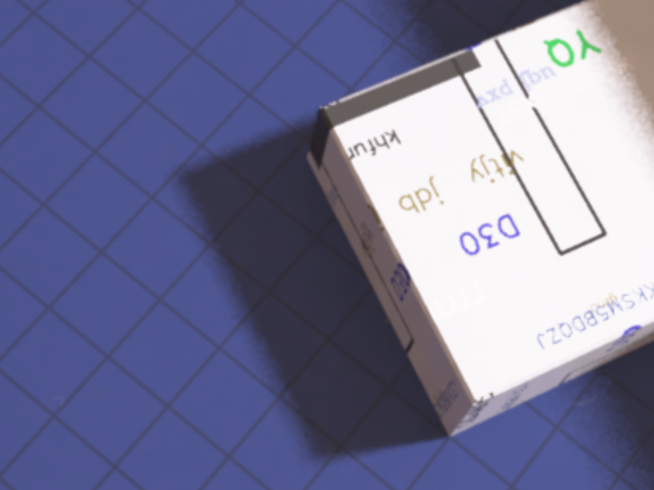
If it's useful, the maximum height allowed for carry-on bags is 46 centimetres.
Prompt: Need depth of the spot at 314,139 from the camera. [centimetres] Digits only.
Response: 33.4

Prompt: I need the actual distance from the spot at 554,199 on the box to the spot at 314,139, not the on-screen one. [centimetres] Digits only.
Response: 5.2

